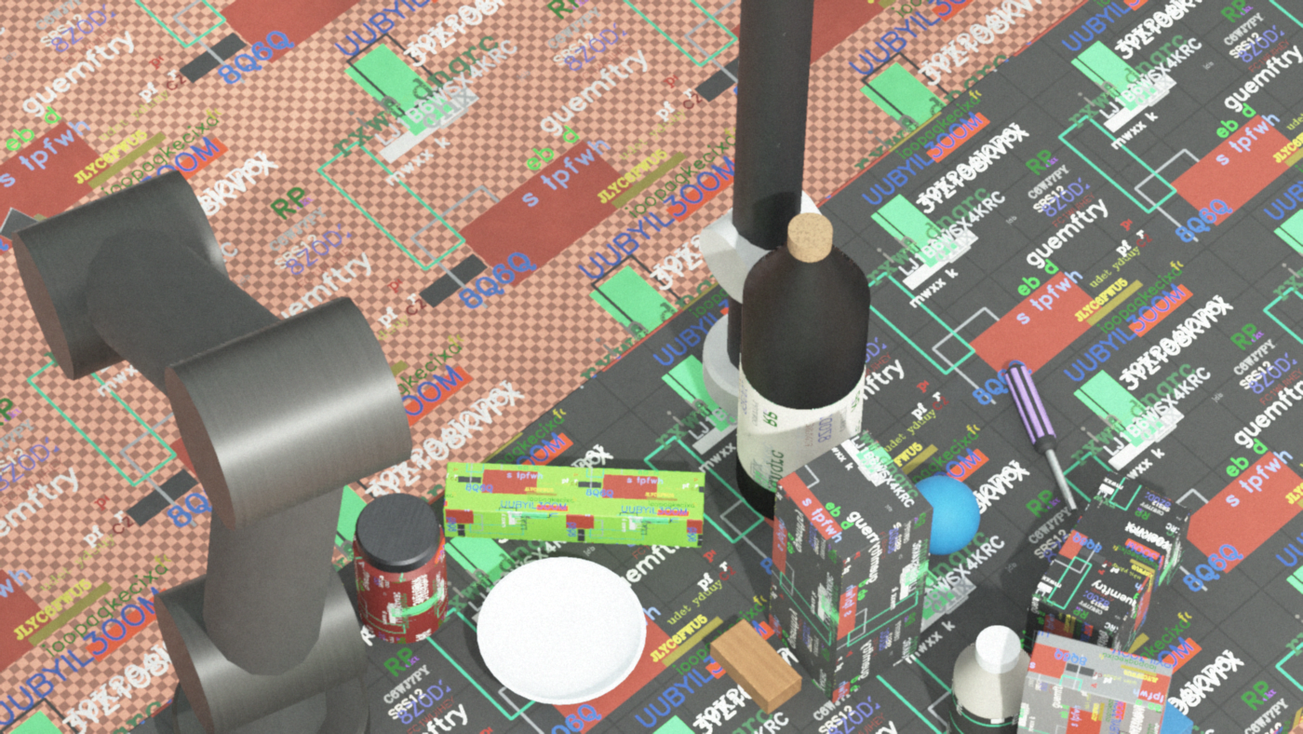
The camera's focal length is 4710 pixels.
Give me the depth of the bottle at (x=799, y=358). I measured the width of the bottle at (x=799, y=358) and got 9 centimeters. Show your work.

Physical size = 9.0 cm (your figure)
Edges: (740, 364), (865, 369)
Apparent size = sqrt((865 - 740)^2 + (369 - 364)^2) = 125 px
Distance from the camera = focal length * physical size / apparent size = 4710 * 9.0 / 125 = 339.1 cm
